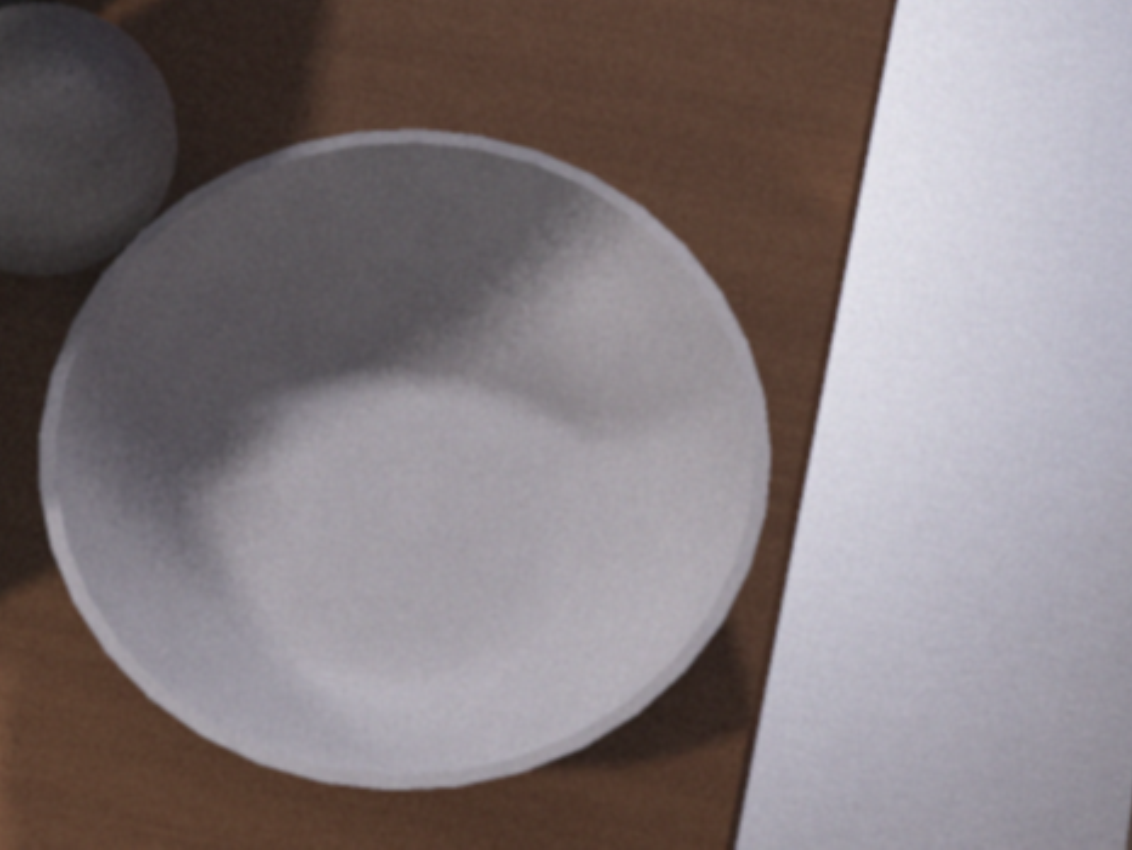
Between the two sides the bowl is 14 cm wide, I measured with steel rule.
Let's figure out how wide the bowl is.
14 cm.
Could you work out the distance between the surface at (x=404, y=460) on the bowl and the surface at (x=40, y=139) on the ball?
9.7 cm.
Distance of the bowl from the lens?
71.9 cm.
